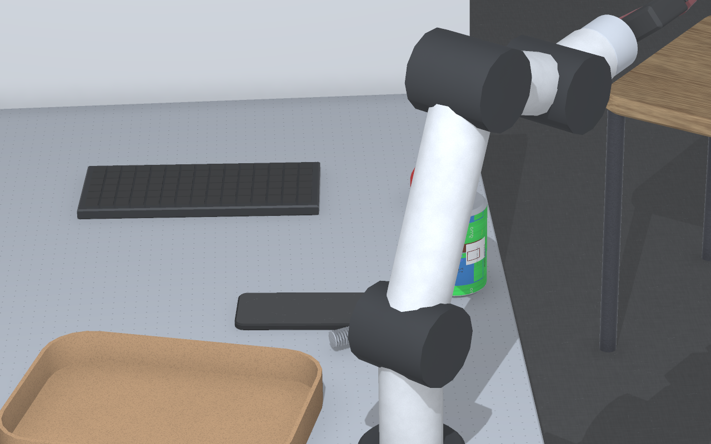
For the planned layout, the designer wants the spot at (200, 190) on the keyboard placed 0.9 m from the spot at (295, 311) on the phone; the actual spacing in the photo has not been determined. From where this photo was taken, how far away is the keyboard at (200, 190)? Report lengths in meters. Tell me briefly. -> Close to 2.8 m.
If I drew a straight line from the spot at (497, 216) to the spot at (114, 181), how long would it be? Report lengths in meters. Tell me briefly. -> Looks like 1.4 m.
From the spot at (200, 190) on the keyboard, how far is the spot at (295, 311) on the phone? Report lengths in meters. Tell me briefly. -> Estimated: 0.3 m.
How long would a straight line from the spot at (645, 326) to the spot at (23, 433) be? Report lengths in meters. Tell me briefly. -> About 1.6 m.
